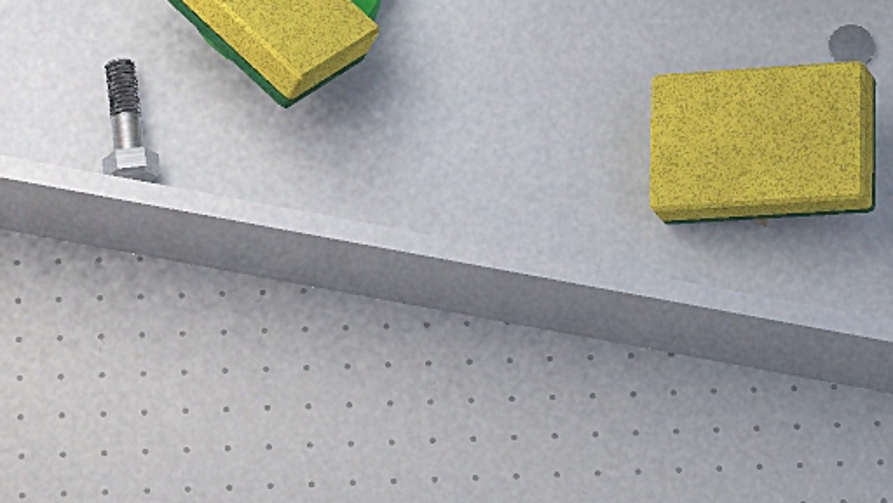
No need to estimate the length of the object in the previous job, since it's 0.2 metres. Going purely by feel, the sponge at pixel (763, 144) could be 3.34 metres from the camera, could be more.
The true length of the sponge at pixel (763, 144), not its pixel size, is 0.12 metres.
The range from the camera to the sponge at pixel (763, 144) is 2.58 metres.
